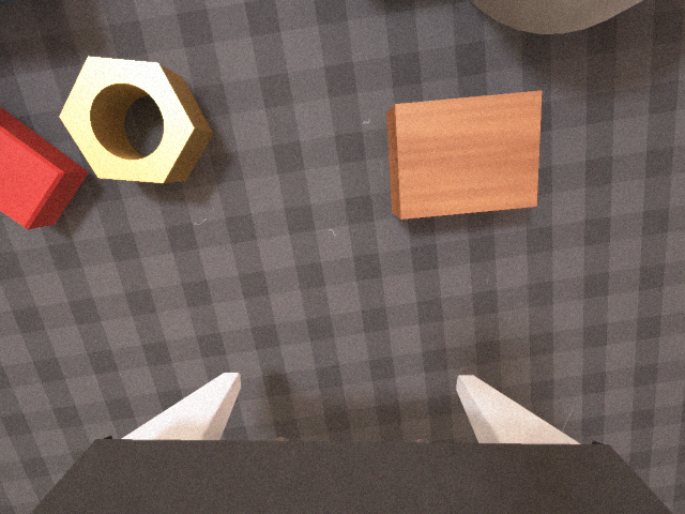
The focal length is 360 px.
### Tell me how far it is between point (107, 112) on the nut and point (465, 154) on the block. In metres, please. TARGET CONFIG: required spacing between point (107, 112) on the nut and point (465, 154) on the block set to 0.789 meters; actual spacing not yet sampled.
Around 0.129 meters.

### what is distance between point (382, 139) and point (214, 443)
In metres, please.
Around 0.118 meters.

